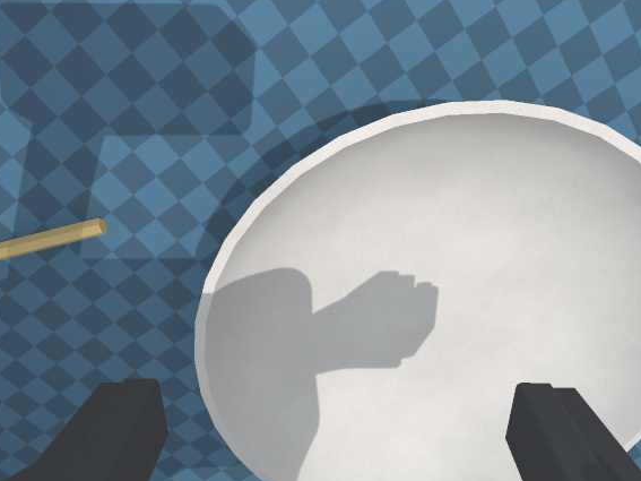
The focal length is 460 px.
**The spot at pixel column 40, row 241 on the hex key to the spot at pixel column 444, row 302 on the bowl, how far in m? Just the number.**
0.142

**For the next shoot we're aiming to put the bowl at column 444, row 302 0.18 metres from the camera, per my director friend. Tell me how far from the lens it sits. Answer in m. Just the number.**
0.17

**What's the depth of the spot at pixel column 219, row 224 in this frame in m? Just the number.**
0.159

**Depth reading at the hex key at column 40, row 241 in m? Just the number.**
0.155

